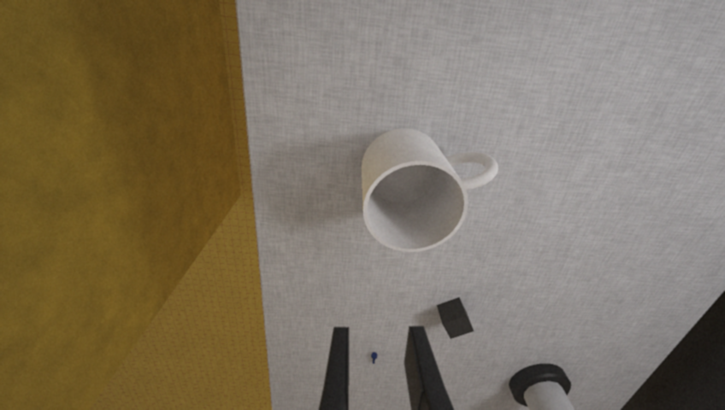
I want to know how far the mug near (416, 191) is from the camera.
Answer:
33.6 cm
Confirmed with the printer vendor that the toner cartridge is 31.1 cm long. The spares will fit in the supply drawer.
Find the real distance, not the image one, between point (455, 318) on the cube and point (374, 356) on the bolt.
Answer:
14.6 cm
